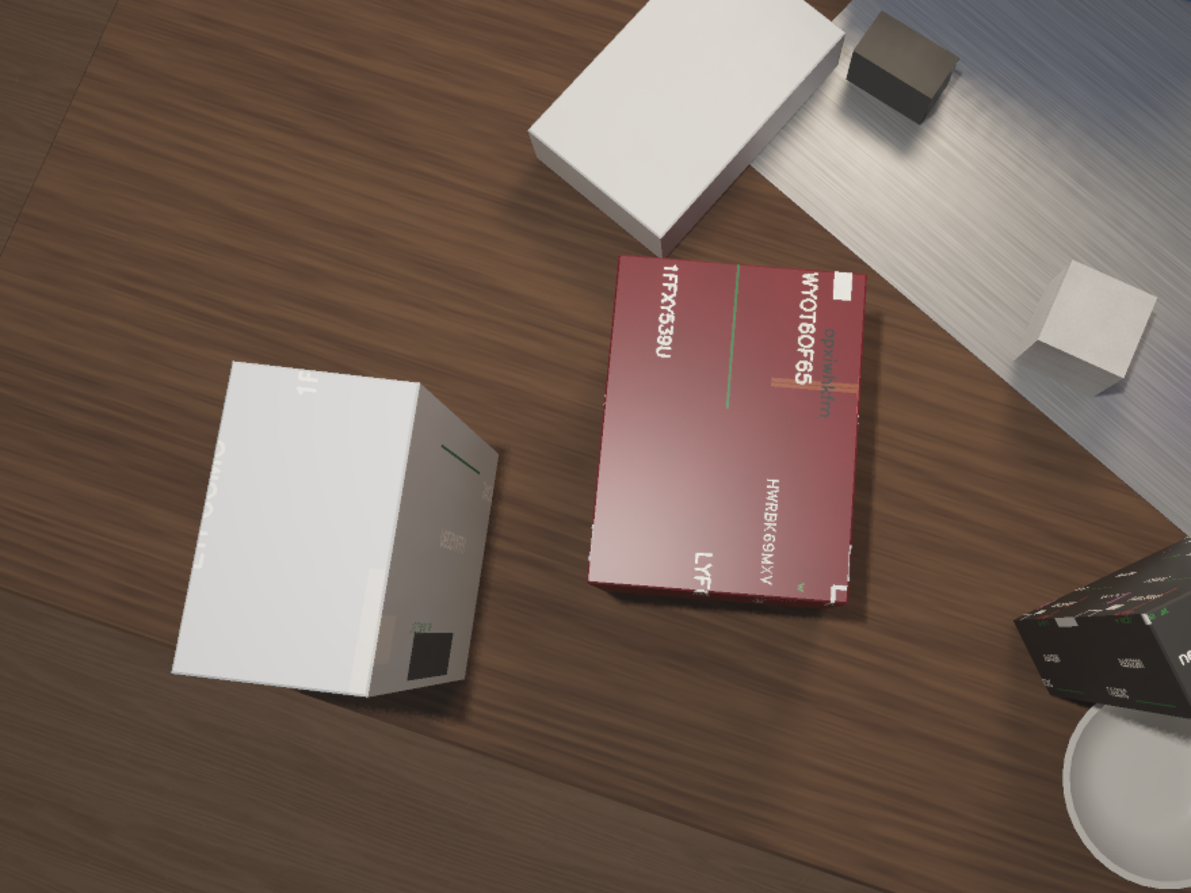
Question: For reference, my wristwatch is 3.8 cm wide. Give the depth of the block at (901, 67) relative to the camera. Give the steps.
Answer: True size ≈ 4.6 cm
Edge pixels: (860, 42), (942, 93)
Size in pixels = √((942 − 860)² + (93 − 42)²) = 97 px
Focal length ≈ 1140 px
Depth = focal length × true size / size in pixels = 1140 × 4.6 / 97 = 54.1 cm
